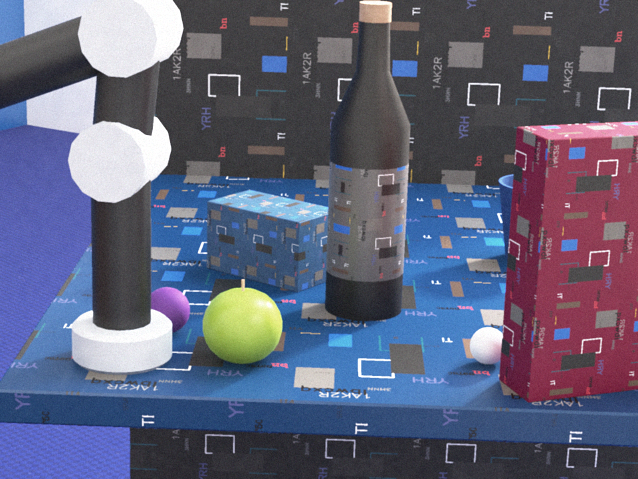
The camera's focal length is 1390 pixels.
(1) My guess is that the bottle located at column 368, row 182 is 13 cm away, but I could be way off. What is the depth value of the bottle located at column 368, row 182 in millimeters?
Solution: About 1308 millimetres.
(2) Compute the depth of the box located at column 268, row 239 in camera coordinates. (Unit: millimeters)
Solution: 1434 millimetres.
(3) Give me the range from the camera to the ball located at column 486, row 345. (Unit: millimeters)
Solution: 1226 millimetres or so.
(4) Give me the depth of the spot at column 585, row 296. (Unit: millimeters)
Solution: About 1151 millimetres.
